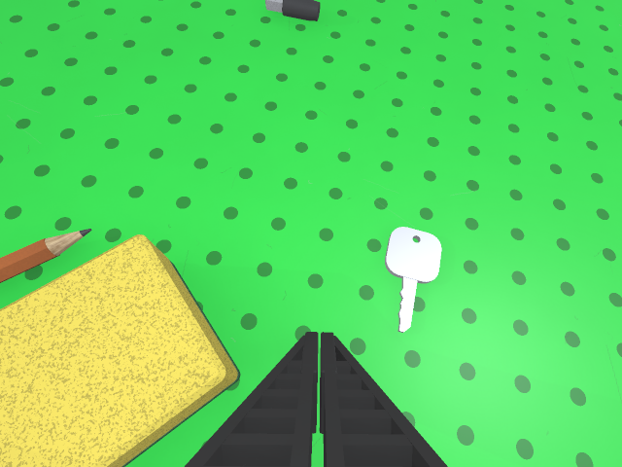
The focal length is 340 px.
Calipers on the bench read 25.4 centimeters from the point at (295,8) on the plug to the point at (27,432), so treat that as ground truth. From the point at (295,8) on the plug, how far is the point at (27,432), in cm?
25.4 centimetres
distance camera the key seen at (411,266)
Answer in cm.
~16 centimetres
